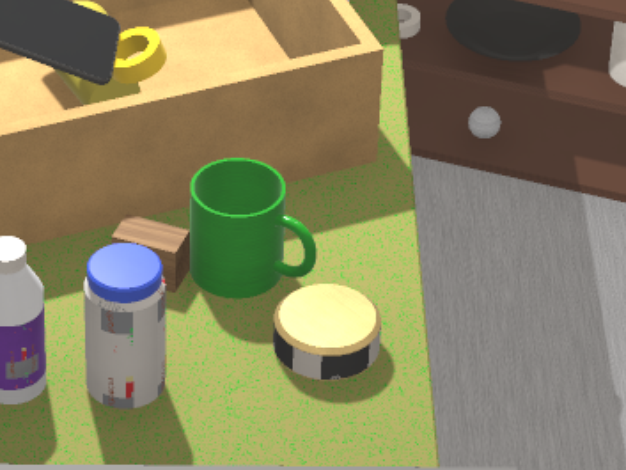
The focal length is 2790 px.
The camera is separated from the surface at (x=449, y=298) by 3.73 m.
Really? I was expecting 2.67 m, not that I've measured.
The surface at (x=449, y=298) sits 3.73 m from the camera.
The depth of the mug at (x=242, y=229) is 2.23 m.
